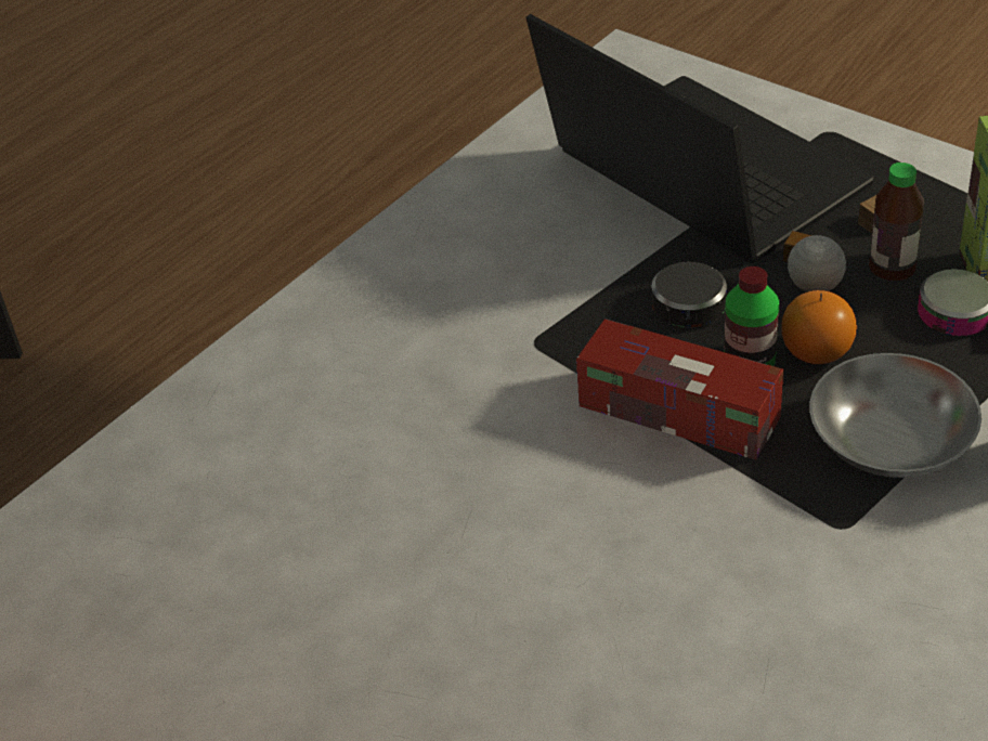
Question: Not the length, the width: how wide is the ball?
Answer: ~0.07 meters

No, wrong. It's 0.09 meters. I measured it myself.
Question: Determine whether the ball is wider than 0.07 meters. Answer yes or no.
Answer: Yes

